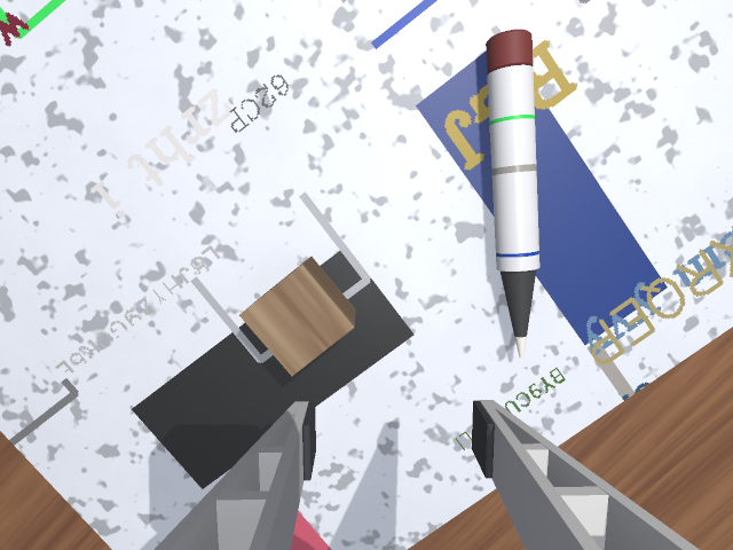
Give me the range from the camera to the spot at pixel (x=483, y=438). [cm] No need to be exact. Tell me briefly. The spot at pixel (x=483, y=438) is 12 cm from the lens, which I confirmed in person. 12 cm from the camera.
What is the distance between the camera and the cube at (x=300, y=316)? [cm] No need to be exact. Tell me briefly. That's 18 cm.
